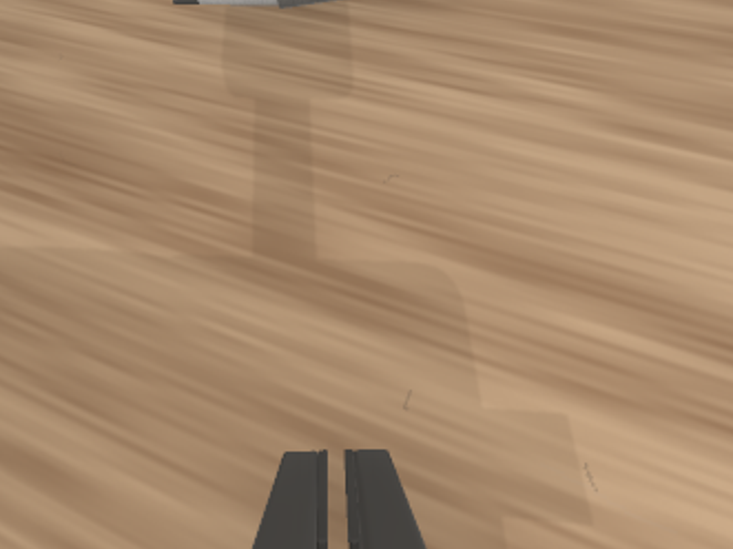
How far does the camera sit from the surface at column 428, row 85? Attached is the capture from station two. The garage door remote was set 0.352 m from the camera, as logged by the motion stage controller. Around 0.176 m.
